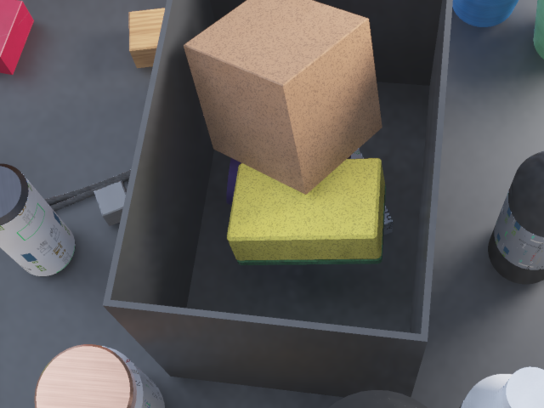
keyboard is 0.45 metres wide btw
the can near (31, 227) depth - 0.72 metres
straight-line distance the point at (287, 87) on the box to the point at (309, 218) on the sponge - 0.105 metres
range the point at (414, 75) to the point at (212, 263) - 0.253 metres
